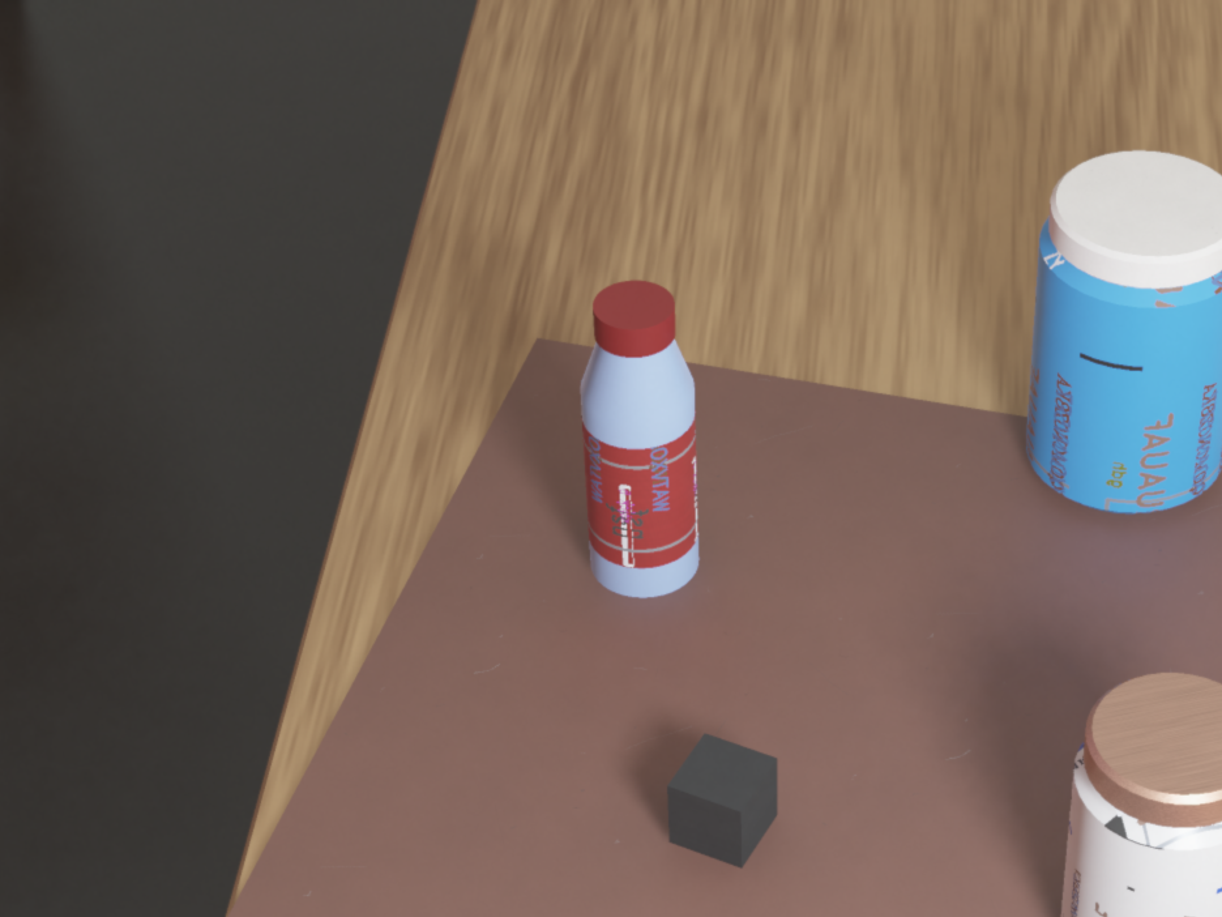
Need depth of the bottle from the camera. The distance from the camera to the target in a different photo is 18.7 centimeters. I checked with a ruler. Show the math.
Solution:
Actual size: about 4.2 cm
Endpoints: (583, 440), (695, 437)
Size in the image = sqrt((695 - 583)^2 + (440 - 437)^2) = 112 px
Focal length: about 2940 px
Depth = focal length * actual size / size in the image = 2940 * 4.2 / 112 = 110.2 cm
